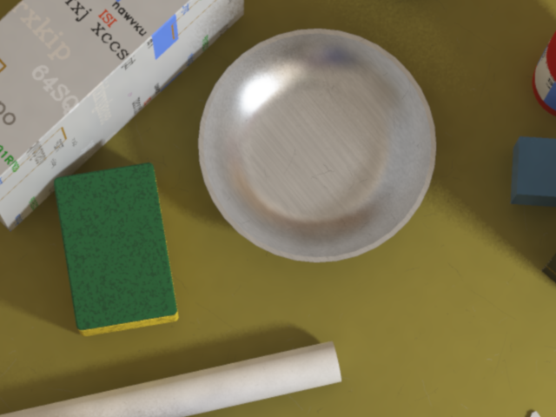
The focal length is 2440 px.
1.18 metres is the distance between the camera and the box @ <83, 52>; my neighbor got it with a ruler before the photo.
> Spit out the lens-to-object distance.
1.18 metres.
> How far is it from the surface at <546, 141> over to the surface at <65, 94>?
About 0.26 metres.
